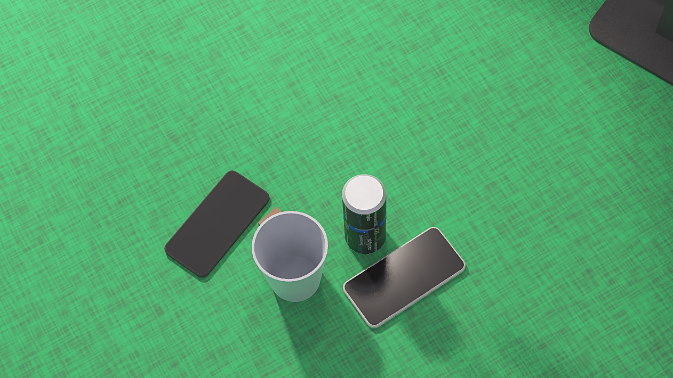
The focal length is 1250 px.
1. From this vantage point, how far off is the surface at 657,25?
Roughly 1.72 meters.
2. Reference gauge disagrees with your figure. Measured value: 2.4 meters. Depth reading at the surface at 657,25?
2.4 meters.
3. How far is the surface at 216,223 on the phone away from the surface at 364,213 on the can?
Roughly 0.32 meters.
